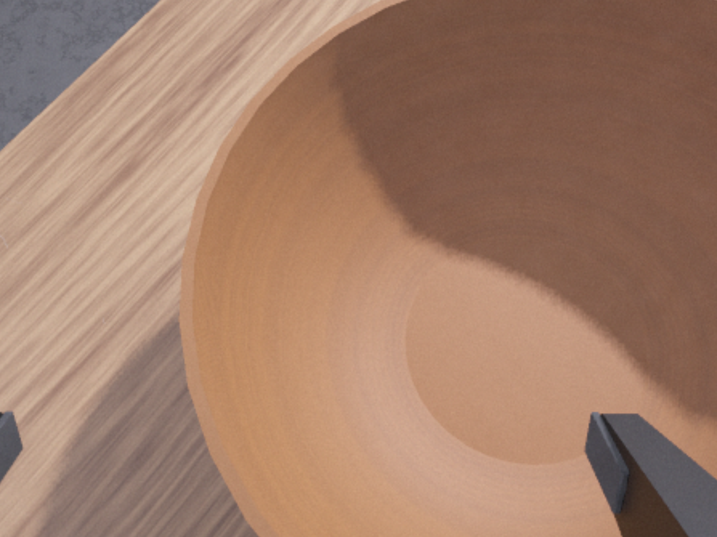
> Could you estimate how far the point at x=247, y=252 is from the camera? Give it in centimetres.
18.3
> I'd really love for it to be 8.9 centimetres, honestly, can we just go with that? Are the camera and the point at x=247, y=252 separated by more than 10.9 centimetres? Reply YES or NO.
YES
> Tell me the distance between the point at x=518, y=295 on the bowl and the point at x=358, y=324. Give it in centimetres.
5.2
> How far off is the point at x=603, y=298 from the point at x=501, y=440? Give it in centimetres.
5.6
